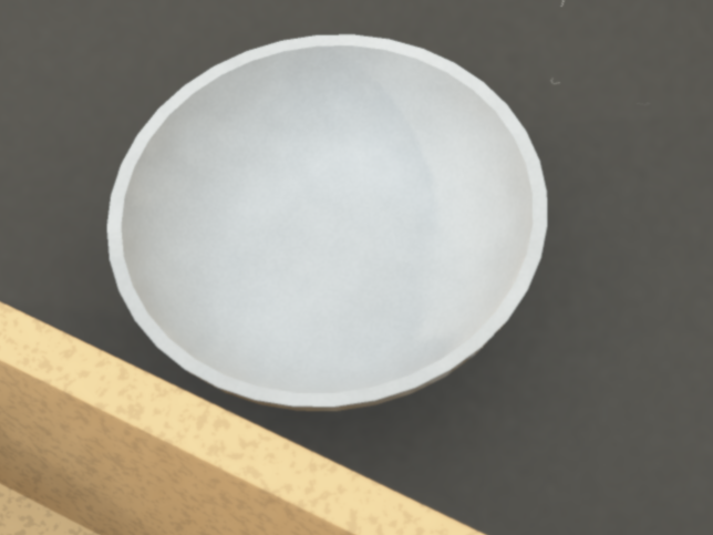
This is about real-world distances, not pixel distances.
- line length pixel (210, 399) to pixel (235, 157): 58 mm.
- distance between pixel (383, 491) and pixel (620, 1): 188 mm.
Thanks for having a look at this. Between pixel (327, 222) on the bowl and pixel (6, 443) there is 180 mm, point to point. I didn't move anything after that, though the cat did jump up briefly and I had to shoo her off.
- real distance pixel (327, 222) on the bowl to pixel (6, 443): 180 mm.
